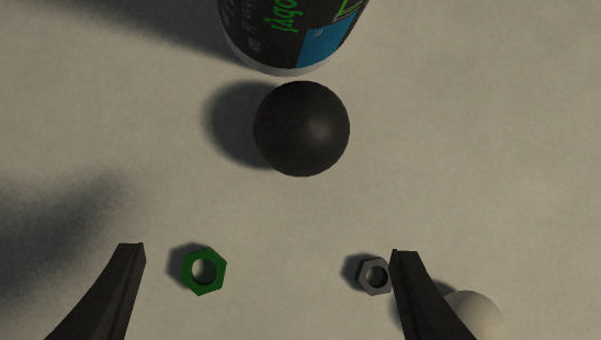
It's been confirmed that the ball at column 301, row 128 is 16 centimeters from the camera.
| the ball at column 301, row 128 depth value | 16 centimeters |
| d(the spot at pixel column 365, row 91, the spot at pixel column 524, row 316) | 10.8 centimeters |
